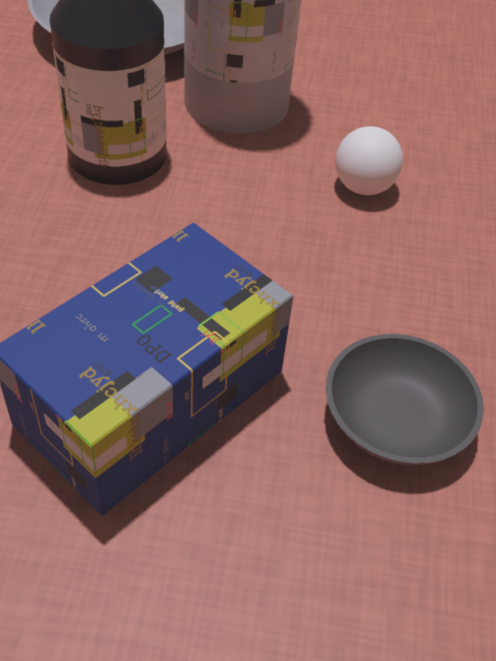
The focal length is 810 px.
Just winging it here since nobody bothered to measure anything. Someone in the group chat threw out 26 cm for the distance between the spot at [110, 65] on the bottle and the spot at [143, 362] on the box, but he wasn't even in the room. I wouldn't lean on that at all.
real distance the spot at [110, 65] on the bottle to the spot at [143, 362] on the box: 19.6 cm.
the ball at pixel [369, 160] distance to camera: 49.8 cm.
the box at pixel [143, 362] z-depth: 35.3 cm.
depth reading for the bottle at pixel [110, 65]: 45.7 cm.
